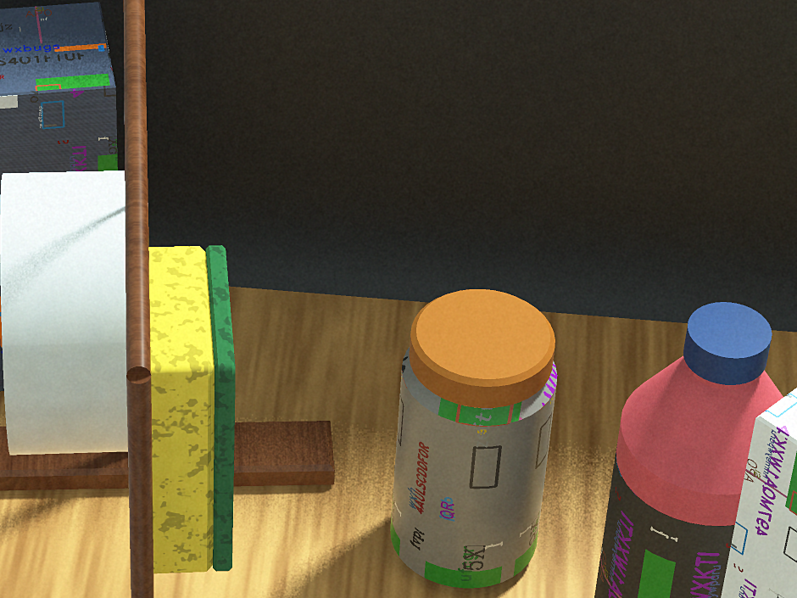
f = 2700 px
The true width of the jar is 5.8 cm.
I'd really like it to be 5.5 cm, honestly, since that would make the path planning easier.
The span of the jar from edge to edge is 5.8 cm.
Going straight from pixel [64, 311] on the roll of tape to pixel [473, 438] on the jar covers 18.1 cm.
